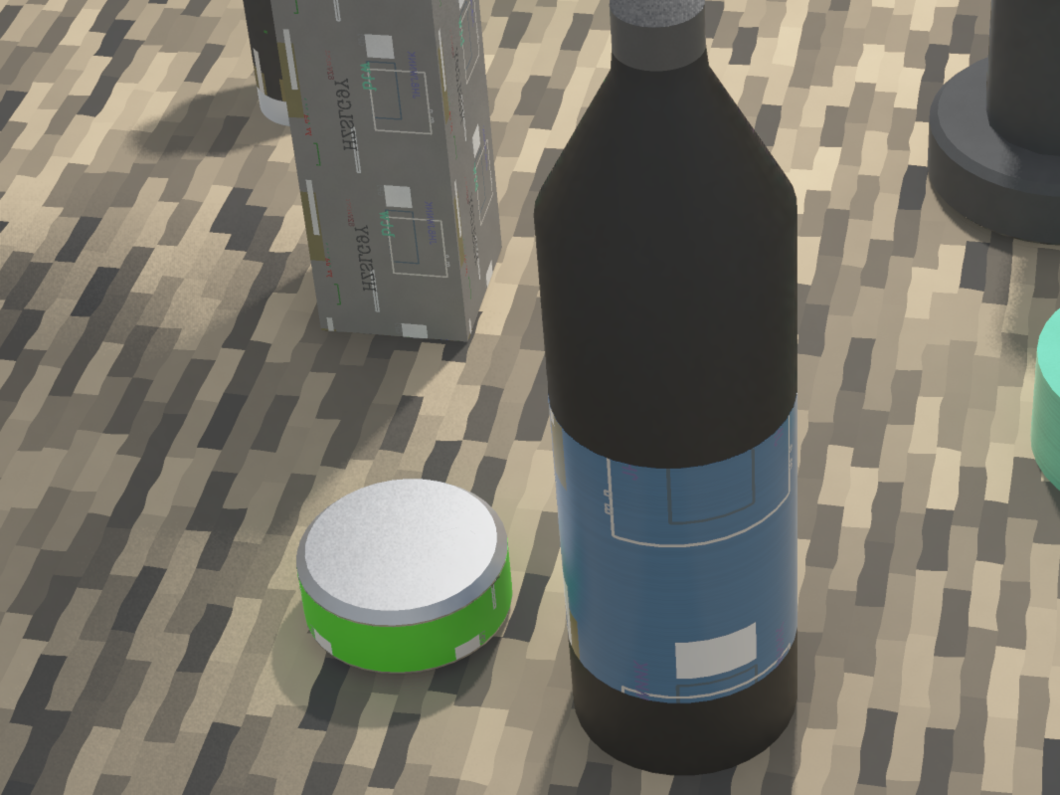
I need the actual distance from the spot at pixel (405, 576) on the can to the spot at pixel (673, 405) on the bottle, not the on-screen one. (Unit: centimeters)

20 cm.

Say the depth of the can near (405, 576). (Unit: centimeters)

99.4 cm.

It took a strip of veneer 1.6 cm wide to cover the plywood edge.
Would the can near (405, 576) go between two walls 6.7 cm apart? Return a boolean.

False

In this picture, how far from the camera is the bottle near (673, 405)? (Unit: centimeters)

83.8 cm.

